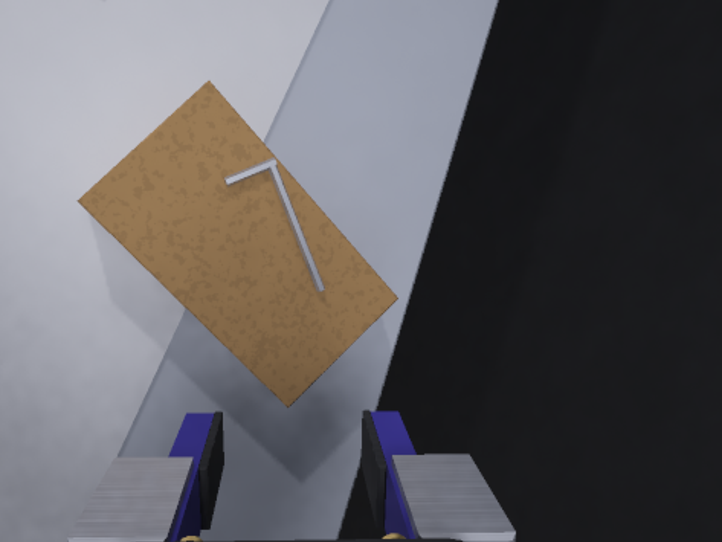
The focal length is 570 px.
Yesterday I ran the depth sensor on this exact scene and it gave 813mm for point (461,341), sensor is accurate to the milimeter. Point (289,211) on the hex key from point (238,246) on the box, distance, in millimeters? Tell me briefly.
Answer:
Straight line: 28mm.
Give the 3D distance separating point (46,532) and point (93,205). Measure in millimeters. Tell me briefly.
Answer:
Straight line: 173mm.
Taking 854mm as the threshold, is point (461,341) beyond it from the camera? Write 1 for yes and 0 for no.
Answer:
0
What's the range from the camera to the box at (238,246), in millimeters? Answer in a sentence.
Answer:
The depth is 260mm.
